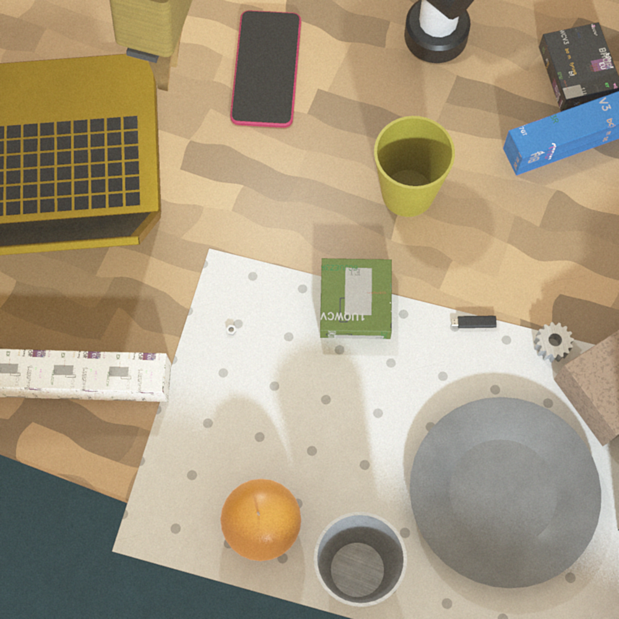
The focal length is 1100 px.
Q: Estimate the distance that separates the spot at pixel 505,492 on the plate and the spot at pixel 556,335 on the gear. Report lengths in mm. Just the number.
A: 175
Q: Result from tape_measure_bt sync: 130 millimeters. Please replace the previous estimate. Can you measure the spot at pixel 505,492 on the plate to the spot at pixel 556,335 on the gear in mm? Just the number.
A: 130
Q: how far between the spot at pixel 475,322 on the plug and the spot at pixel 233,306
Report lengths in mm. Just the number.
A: 193
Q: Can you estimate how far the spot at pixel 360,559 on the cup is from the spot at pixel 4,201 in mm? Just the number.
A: 410
